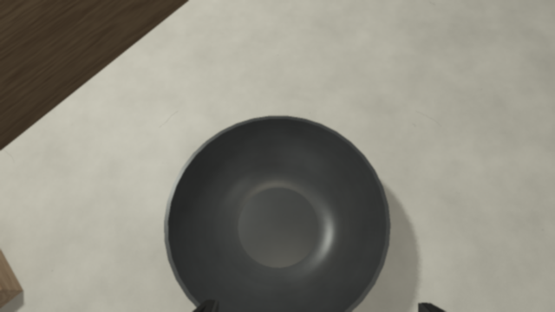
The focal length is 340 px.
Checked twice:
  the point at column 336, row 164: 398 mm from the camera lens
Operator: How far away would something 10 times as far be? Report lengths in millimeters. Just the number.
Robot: 3980
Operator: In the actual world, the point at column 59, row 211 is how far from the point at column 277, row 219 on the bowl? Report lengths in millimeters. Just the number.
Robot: 274
